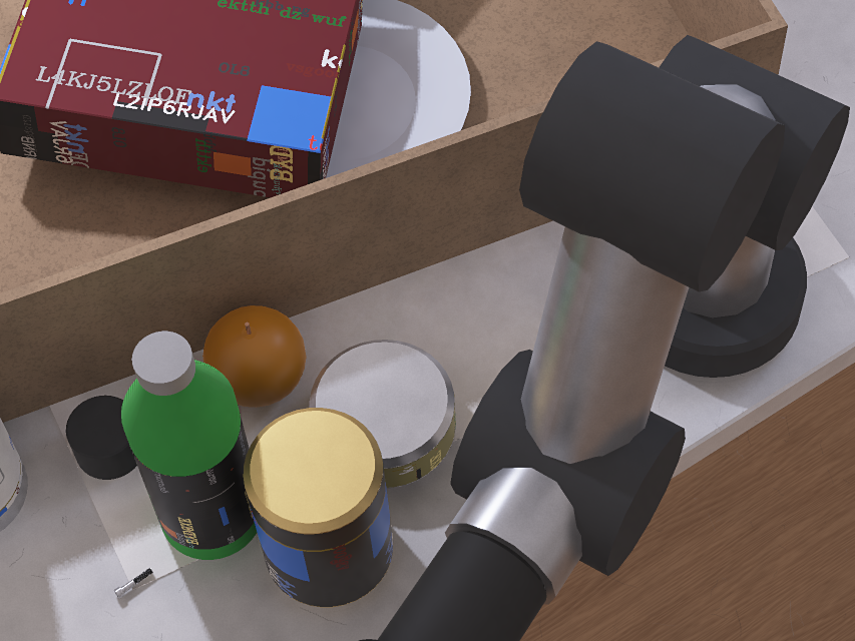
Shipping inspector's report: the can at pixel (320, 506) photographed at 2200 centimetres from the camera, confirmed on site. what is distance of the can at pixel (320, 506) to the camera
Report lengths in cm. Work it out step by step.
2200 centimetres can't be right, so I'll go by the picture.
True span ≈ 7.1 cm
Edge pixels: (254, 518), (387, 496)
Span in the image = sqrt((387 - 254)^2 + (518 - 496)^2) = 135 px
Focal length ≈ 1920 px
Distance = focal length * true span / span in the image = 1920 * 7.1 / 135 = 101.0 cm
